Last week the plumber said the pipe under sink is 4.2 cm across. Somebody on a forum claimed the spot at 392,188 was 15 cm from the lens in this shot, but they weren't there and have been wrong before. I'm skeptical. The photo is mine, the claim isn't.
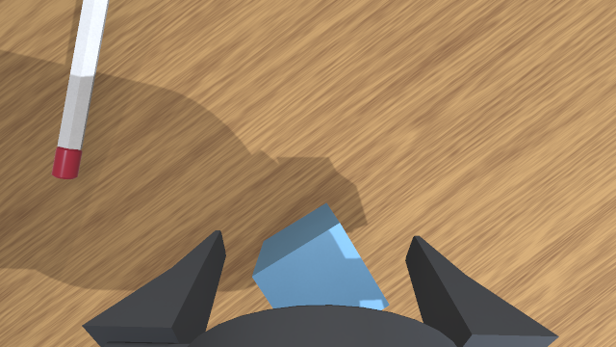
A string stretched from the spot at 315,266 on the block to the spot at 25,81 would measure 16 cm.
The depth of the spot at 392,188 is 13.7 cm.
